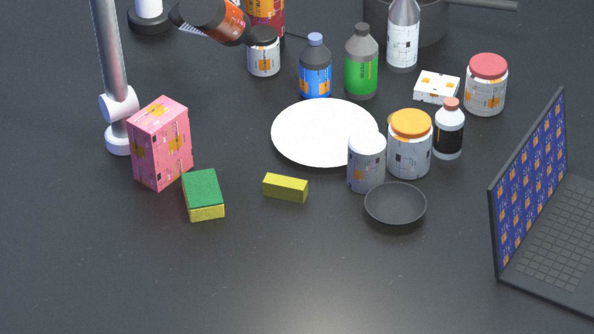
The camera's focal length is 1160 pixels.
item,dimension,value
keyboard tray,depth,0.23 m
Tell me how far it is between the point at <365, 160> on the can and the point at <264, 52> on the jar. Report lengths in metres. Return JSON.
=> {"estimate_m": 0.43}
